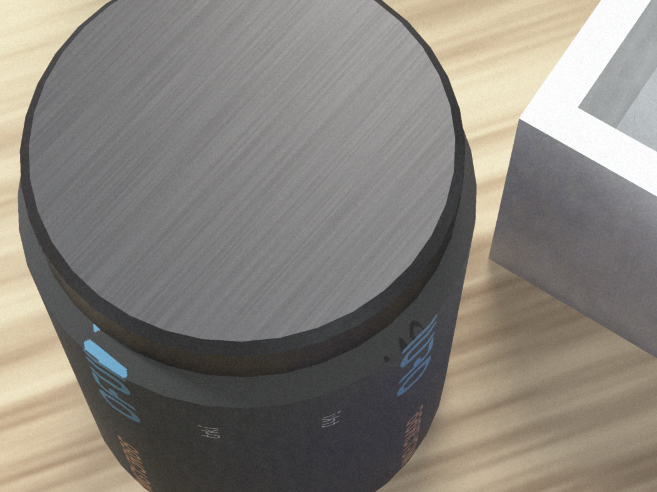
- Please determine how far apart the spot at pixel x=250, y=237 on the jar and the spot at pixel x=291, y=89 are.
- roughly 3.1cm
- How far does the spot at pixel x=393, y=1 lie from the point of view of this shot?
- roughly 44.6cm
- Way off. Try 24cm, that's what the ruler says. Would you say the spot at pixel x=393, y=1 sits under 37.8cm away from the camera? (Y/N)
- Y
